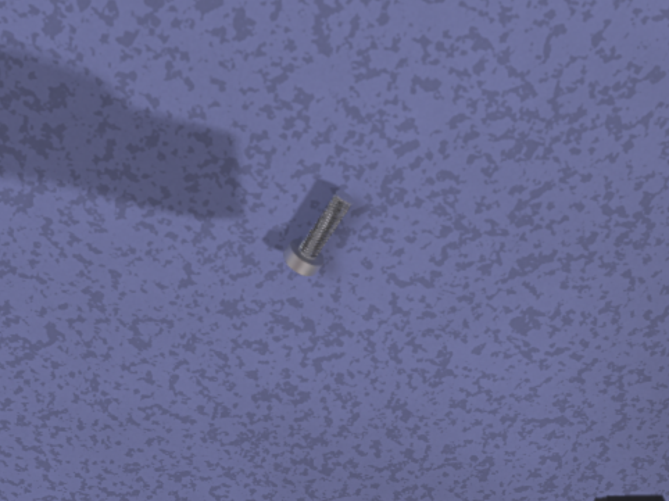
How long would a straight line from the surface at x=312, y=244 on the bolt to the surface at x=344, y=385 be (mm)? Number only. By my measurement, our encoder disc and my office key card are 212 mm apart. 53
